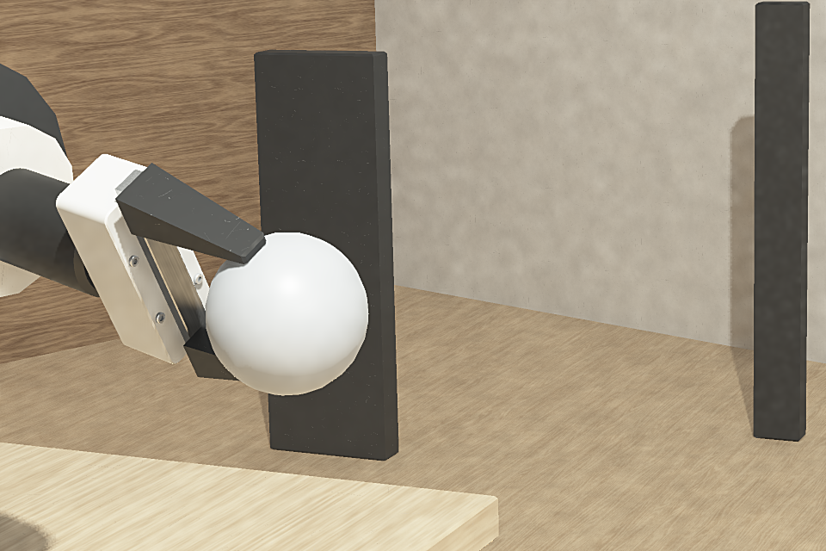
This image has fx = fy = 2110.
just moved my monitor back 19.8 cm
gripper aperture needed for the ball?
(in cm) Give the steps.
Distance ≈ 85.3 cm
Endpoints: (218, 359), (356, 271)
Apparent size = √((356 - 218)² + (359 - 271)²) = 164 px
True size = distance · apparent size / focal length = 85.3 · 164 / 2110 = 6.6 cm
